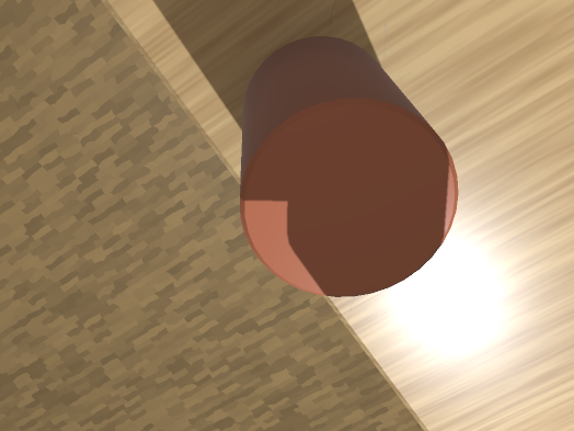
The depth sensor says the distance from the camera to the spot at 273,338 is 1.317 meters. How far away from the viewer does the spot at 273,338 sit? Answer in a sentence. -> The depth is 1.317 meters.
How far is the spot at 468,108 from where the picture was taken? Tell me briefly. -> 0.241 meters.
